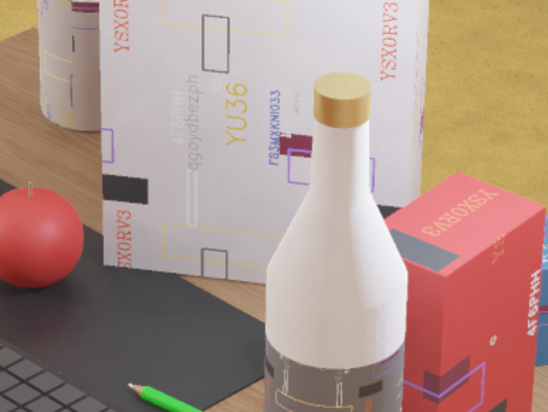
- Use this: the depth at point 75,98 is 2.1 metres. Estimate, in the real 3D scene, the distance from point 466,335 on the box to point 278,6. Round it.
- About 0.3 metres
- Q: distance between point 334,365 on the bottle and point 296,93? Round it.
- About 0.3 metres
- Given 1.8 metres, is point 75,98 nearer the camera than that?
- No
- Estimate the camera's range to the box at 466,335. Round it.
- About 1.7 metres
